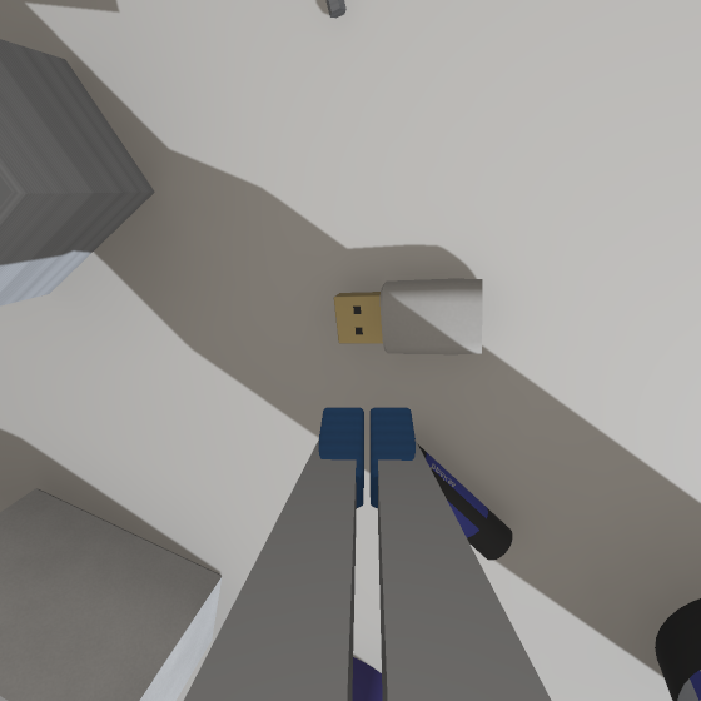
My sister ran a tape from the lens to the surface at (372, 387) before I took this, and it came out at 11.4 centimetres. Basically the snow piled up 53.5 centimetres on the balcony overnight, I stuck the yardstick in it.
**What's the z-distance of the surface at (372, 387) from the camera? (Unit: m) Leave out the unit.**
0.114

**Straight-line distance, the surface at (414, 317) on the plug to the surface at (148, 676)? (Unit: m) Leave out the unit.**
0.137

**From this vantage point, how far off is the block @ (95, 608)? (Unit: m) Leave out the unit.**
0.14

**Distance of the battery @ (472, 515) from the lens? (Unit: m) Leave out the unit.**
0.109

